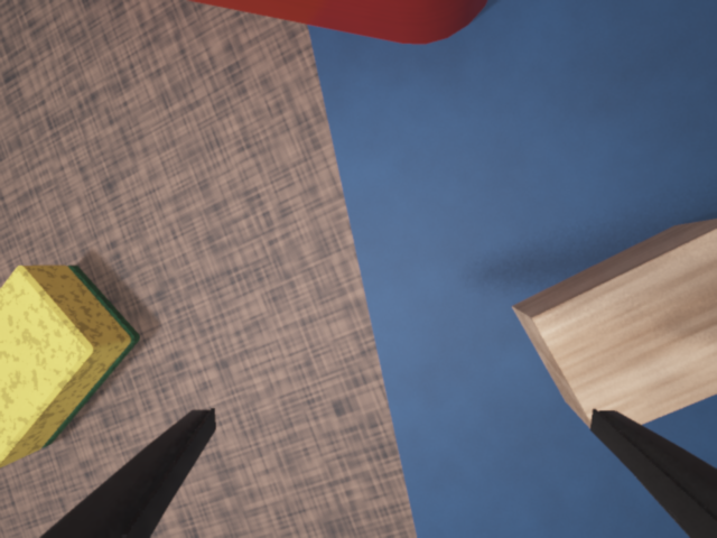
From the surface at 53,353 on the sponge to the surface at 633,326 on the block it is 25.7 centimeters.
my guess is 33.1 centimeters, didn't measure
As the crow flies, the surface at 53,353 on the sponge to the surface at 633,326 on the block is 25.7 centimeters.
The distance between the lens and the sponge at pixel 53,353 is 19.8 centimeters.
